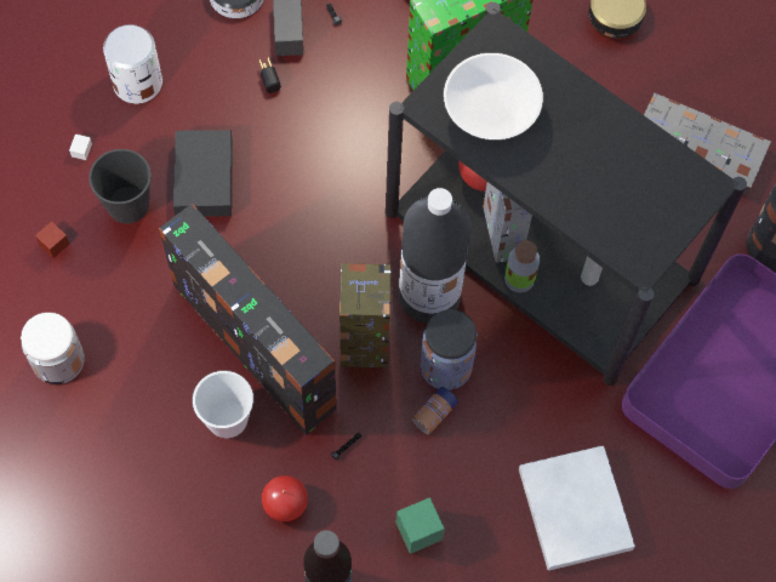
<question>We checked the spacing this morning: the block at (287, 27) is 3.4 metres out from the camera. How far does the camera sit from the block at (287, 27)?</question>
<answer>3.4 metres</answer>
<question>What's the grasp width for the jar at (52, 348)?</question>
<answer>approx. 0.1 metres</answer>
